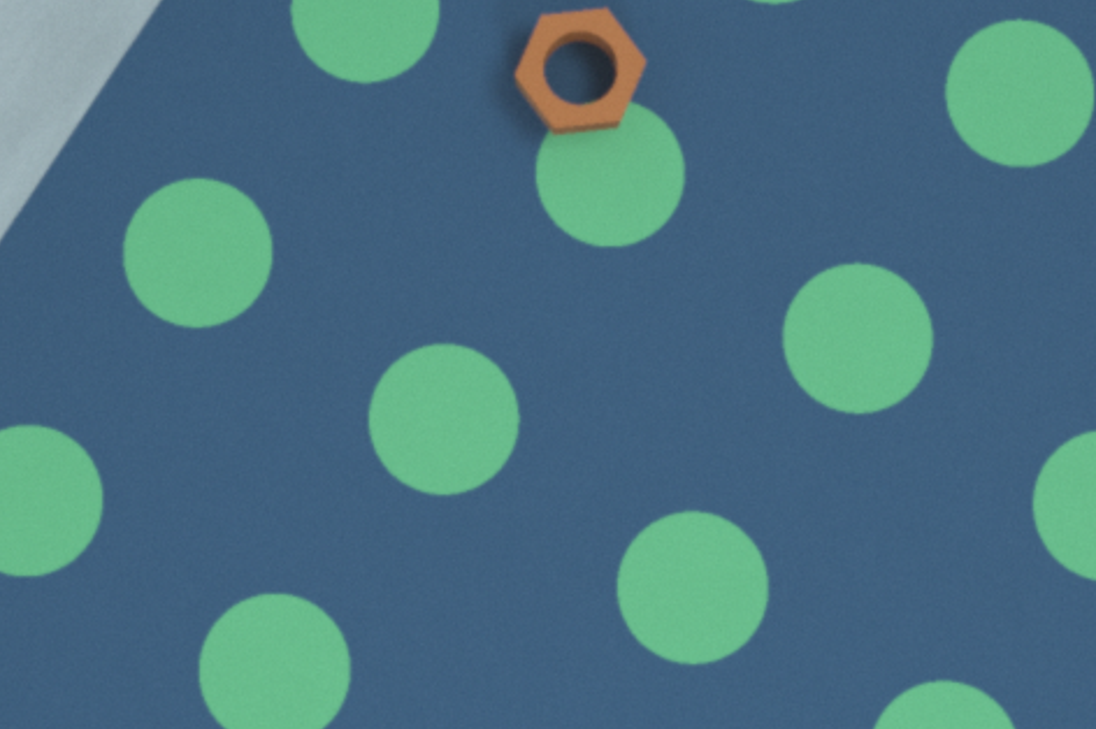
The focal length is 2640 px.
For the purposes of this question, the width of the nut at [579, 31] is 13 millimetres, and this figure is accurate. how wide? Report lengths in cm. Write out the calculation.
Physical size = 1.3 cm (from the question)
No estimate is needed, so the answer is 1.3 cm.
